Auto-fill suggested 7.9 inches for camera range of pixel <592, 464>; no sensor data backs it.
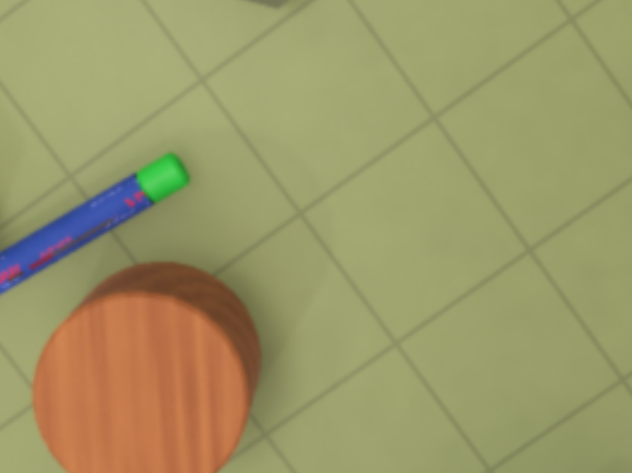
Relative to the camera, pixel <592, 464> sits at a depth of 16.1 inches.
